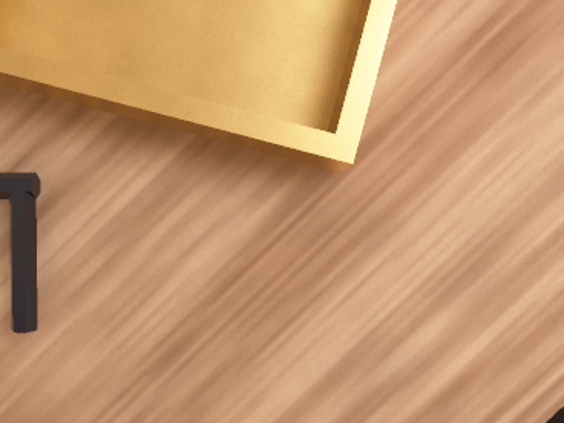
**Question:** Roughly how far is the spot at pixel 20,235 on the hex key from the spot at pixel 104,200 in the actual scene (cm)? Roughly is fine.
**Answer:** 3

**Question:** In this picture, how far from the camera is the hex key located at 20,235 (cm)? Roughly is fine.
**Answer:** 18

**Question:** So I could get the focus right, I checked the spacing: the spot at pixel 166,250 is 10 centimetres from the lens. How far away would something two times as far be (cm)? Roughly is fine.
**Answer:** 20

